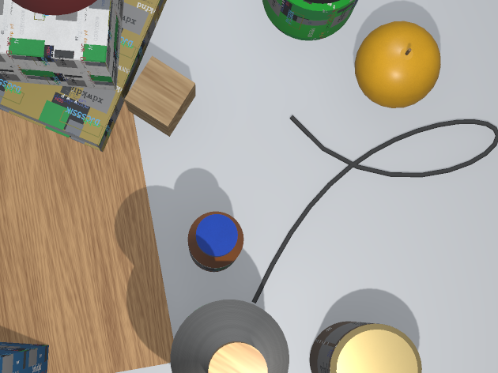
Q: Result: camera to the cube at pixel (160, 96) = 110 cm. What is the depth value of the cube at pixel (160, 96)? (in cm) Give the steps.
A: Depth ≈ 110.0 cm (from the question)
No estimate is needed, so the answer is 110.0 cm.
